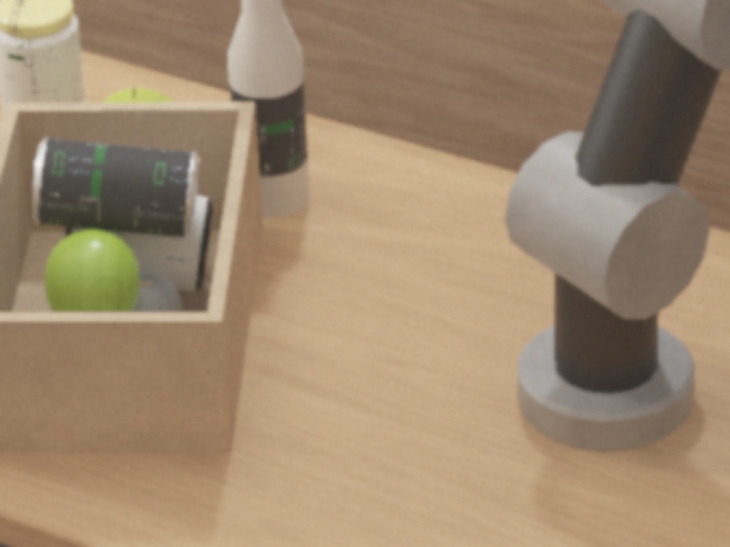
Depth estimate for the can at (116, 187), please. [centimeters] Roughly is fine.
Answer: 246 cm
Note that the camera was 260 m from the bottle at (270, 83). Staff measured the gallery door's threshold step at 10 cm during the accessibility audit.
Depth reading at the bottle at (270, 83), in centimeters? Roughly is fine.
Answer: Roughly 260 cm. The 260 m figure must have the wrong number or unit.
